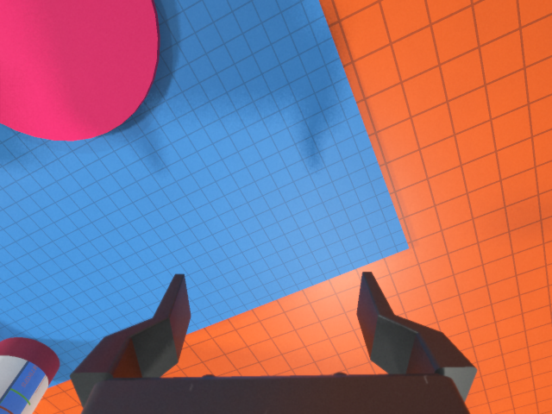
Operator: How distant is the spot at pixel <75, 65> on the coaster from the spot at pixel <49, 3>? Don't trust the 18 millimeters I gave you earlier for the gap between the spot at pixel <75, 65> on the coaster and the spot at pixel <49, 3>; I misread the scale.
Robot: 24 millimeters
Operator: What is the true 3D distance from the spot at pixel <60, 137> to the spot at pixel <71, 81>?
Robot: 29 millimeters
